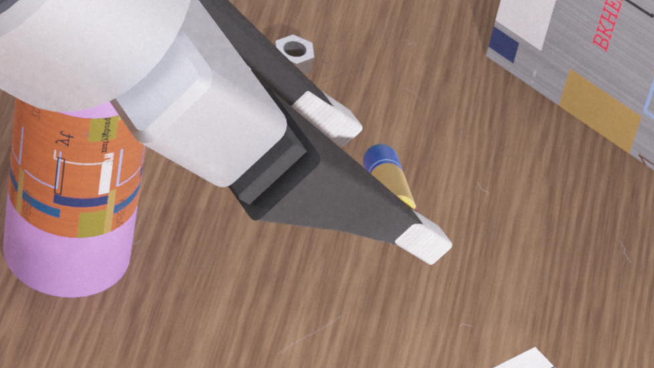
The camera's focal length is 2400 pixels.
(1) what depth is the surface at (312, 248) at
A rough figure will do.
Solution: About 1.16 m from the camera.
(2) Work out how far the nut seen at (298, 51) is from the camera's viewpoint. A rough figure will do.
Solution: That's 1.25 m.
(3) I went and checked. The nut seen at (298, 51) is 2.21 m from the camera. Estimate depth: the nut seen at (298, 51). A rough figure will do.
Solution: 2.21 m.
